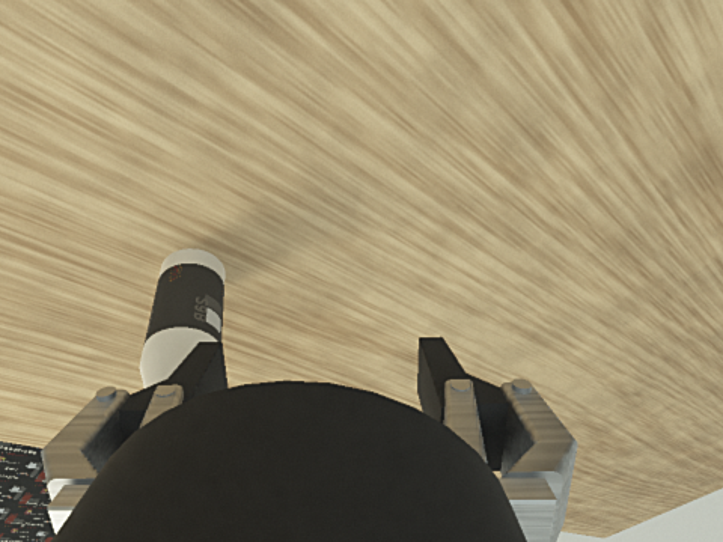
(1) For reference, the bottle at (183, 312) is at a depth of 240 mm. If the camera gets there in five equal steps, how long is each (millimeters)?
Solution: 48 millimetres
